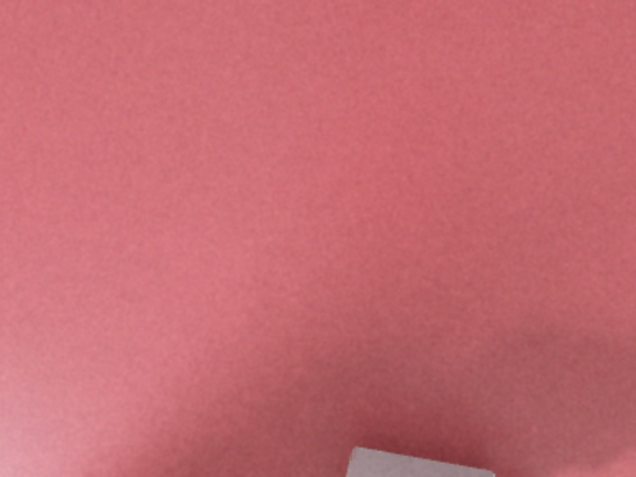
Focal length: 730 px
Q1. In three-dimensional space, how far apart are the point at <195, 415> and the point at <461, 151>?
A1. 4.8 inches

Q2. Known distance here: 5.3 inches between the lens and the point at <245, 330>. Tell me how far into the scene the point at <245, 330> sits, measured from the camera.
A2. 5.3 inches

